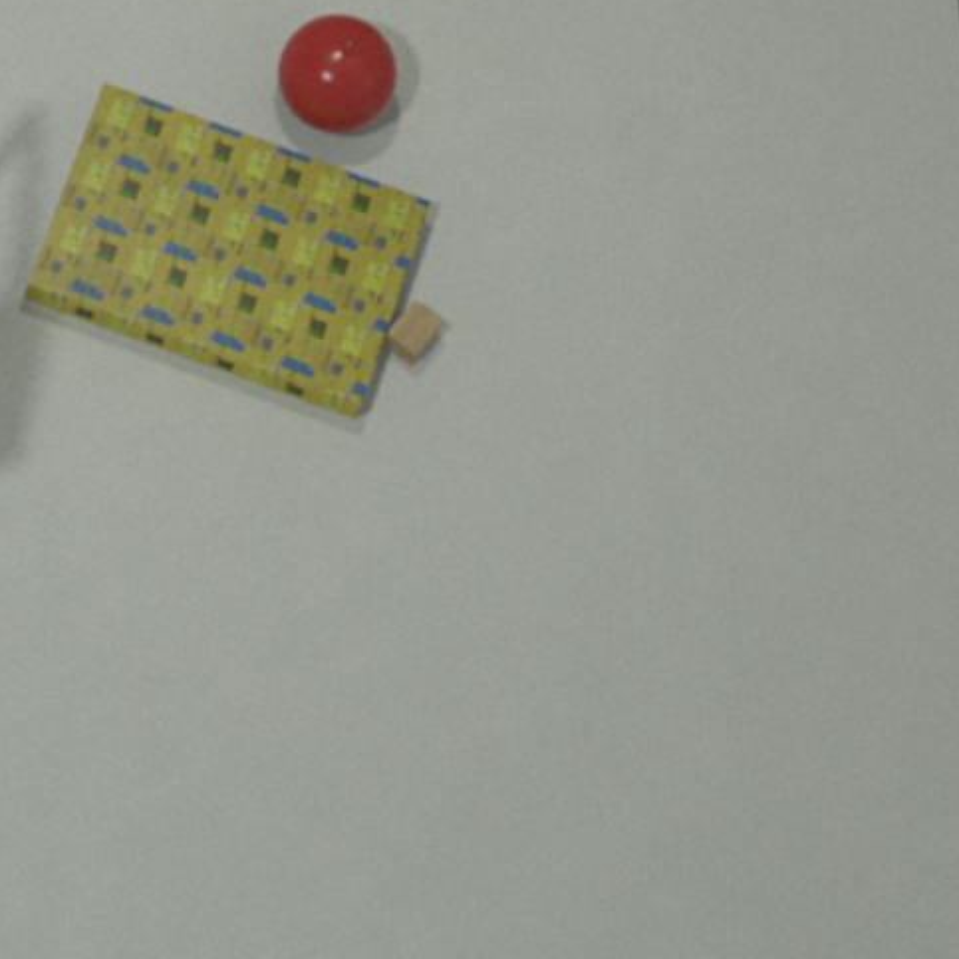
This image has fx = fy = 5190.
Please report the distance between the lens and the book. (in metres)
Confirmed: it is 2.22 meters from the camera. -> Along the camera's viewing axis, the book is 2.22 meters out.
